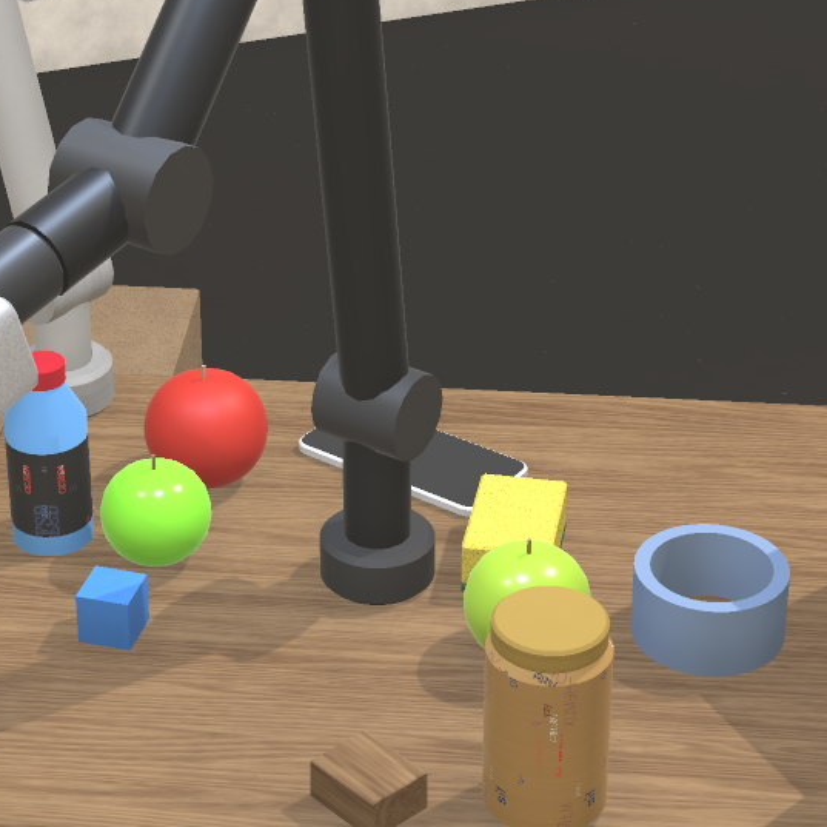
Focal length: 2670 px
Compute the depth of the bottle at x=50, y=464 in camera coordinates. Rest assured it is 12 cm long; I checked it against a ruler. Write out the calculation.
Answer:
True size = 12.0 cm (as stated)
Endpoints: (40, 351), (54, 555)
Size in the image = sqrt((54 - 40)^2 + (555 - 351)^2) = 204 px
Depth = focal length * true size / size in the image = 2670 * 12.0 / 204 = 157.1 cm
